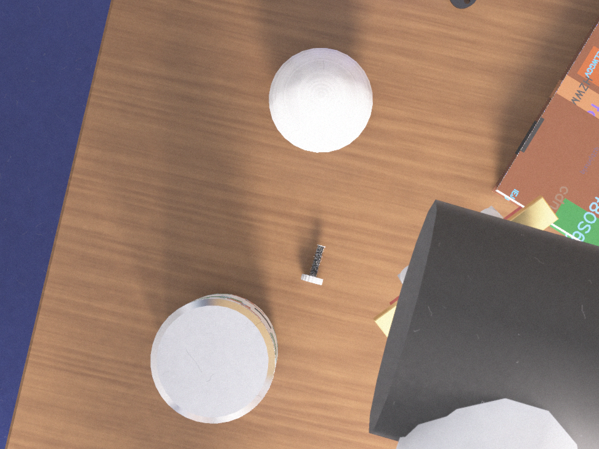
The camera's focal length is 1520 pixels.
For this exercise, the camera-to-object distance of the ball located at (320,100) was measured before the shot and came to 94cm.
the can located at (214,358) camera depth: 89.4cm.
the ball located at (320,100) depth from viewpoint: 94cm.
